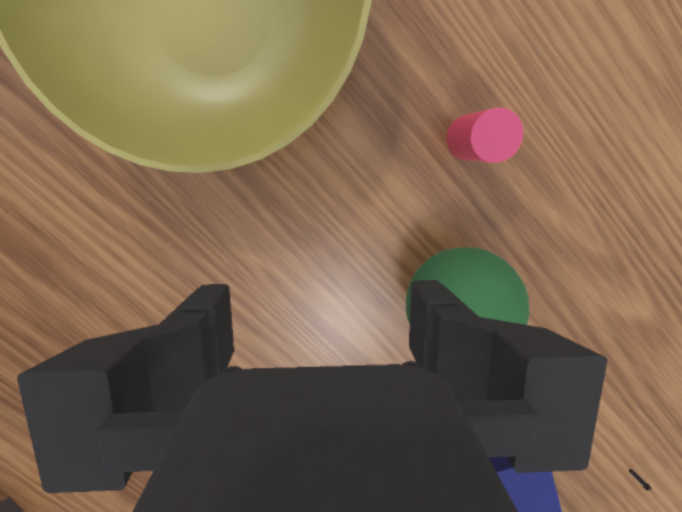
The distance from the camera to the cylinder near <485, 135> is 0.2 m.
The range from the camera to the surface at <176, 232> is 0.25 m.
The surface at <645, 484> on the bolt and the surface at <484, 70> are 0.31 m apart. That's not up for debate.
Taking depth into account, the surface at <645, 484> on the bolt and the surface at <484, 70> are 0.31 m apart.
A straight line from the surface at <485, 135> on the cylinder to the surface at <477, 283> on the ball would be 0.07 m long.
